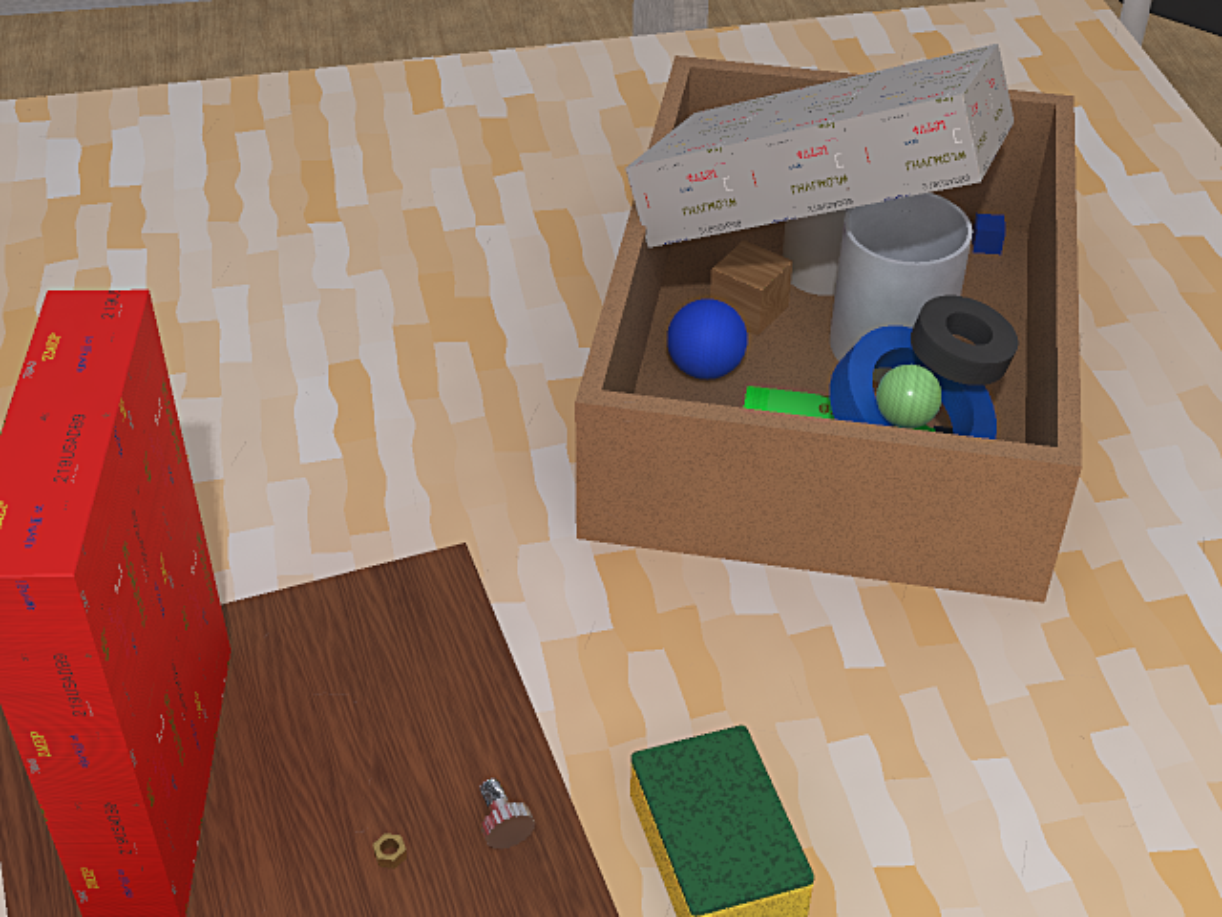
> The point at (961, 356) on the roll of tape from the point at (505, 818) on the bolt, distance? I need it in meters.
0.411
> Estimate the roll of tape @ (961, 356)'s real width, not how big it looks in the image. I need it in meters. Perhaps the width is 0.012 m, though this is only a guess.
0.065
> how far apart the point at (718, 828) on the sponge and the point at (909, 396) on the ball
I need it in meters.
0.297
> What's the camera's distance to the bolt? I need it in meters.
0.938
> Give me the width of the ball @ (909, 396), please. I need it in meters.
0.038
